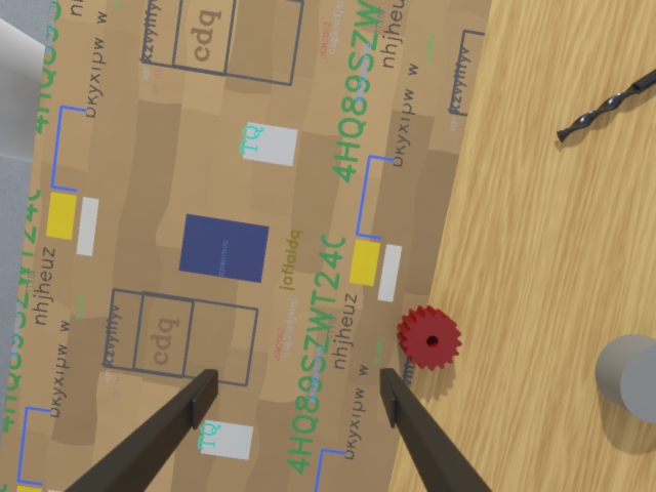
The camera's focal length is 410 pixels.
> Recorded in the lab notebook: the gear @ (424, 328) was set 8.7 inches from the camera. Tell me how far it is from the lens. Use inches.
8.7 inches, as you mentioned.
